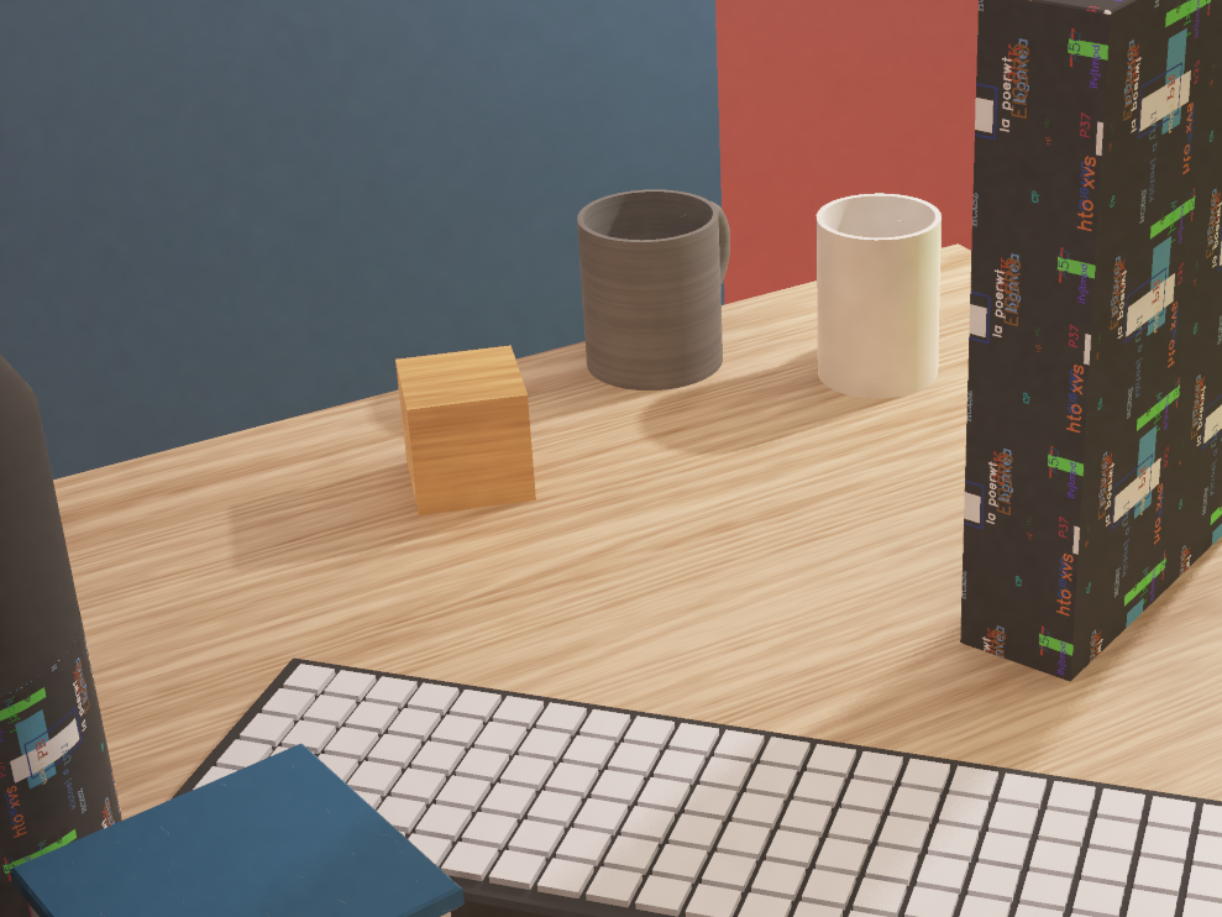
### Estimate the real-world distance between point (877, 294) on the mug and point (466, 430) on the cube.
About 0.235 m.

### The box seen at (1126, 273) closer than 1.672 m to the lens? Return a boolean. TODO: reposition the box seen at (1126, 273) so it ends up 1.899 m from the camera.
True.

